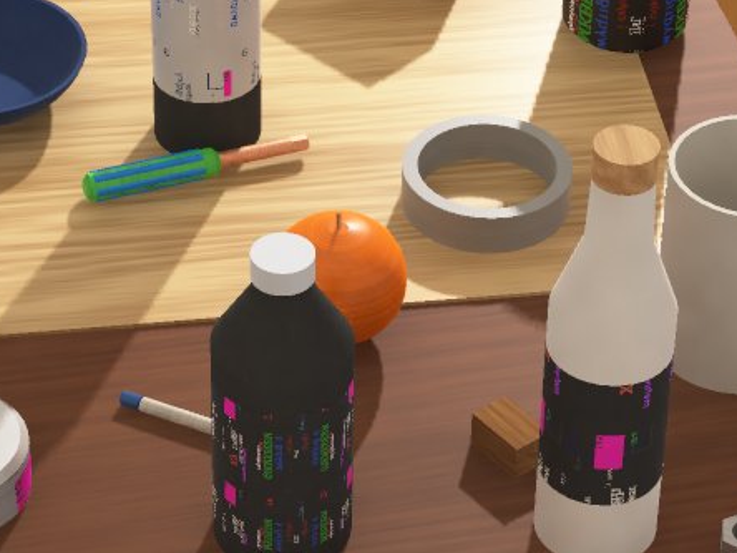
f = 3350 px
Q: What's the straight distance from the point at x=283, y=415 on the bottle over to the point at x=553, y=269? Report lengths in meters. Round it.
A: Roughly 0.3m.
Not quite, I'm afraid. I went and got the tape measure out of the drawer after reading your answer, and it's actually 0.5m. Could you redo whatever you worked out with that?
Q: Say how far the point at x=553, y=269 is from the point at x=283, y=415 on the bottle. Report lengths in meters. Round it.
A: 0.5m.
